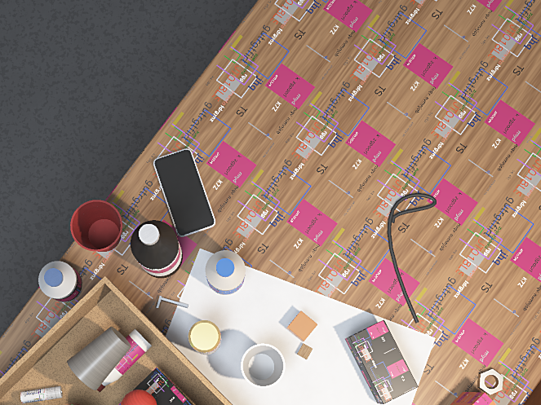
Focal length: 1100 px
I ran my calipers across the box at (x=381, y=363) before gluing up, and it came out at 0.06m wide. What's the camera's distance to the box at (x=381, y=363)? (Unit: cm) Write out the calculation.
Actual size = 6.0 cm (as stated)
Edges: (361, 372), (401, 353)
Size in the image = √((401 - 361)² + (372 - 353)²) = 44 px
Depth = focal length · actual size / size in the image = 1100 · 6.0 / 44 = 150.0 cm
